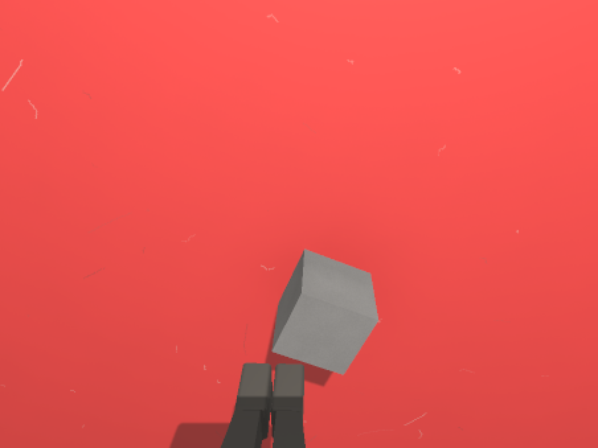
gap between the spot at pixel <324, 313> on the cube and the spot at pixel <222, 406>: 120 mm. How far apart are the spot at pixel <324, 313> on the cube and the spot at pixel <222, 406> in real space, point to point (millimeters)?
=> 120 mm
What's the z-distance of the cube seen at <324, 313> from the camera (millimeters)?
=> 182 mm
